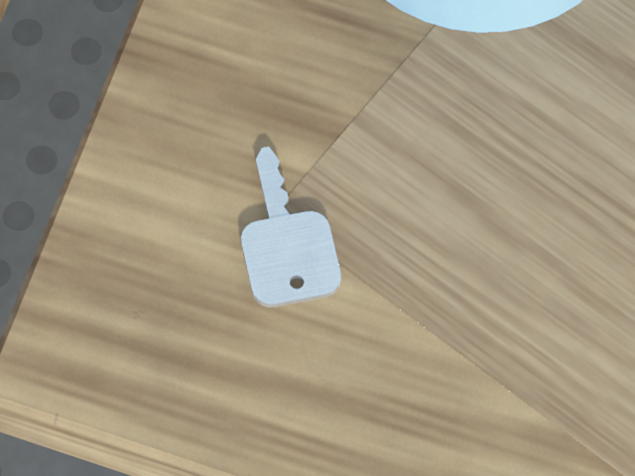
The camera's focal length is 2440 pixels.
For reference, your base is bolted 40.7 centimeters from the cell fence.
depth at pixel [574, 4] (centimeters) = 70.8
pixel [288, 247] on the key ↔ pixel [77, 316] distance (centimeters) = 6.1
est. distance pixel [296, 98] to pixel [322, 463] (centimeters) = 10.8
